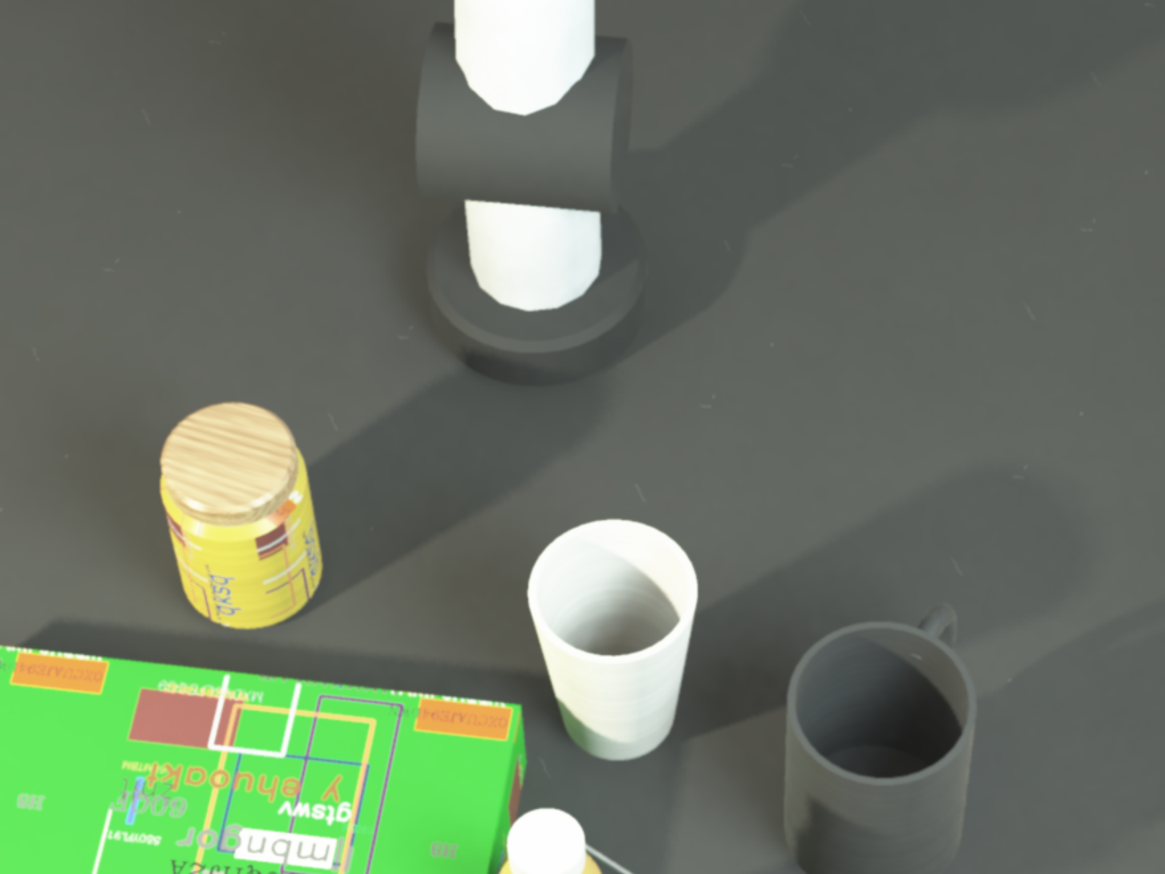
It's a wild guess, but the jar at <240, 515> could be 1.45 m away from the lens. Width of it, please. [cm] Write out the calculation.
Depth ≈ 153.0 cm
Endpoints: (170, 529), (310, 501)
Apparent size = √((310 − 170)² + (529 − 501)²) = 143 px
Focal length ≈ 3510 px
Physical size = depth × apparent size / focal length = 153.0 × 143 / 3510 = 6.2 cm
